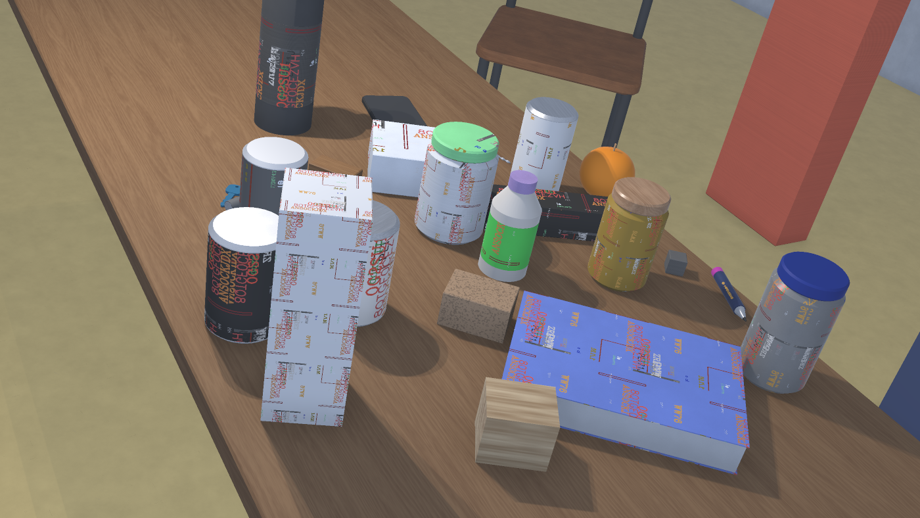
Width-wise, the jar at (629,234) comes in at 2.6 inches.
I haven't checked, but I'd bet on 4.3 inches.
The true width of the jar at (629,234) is 2.6 inches.
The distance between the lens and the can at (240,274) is 34.1 inches.
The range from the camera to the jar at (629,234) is 41.7 inches.
